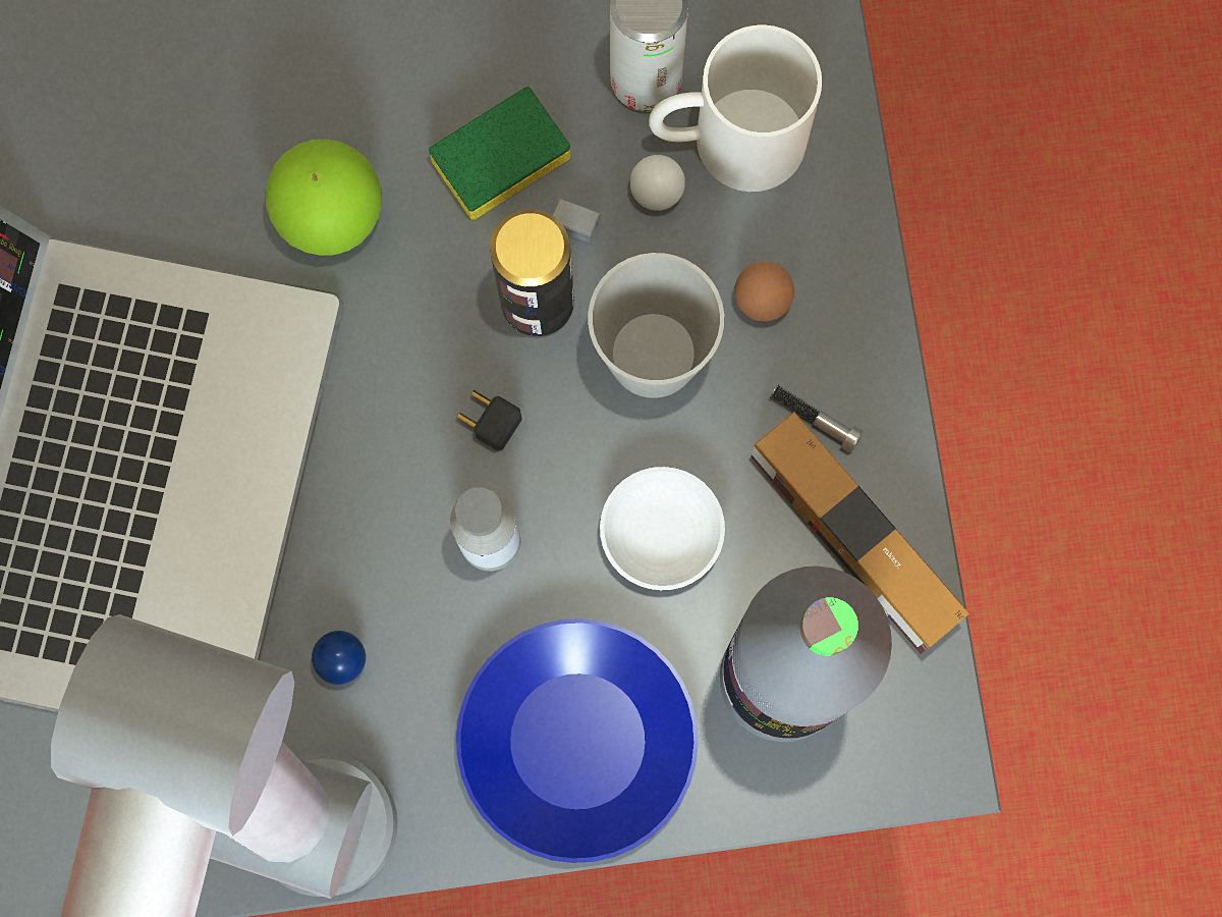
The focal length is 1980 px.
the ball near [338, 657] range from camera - 1343 millimeters
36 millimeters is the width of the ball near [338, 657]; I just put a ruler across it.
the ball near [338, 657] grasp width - 36 millimeters
